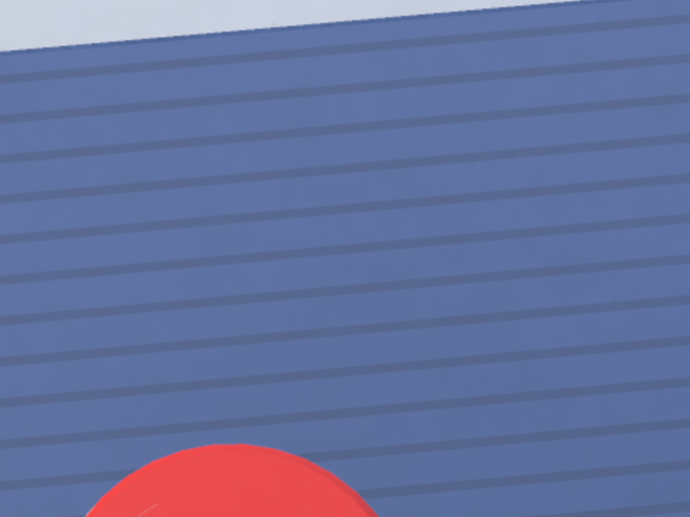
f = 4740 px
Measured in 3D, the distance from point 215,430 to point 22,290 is 59 millimeters.
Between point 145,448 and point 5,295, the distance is 52 millimeters.
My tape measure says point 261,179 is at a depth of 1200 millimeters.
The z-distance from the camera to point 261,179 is 1200 millimeters.
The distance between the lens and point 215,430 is 1180 millimeters.
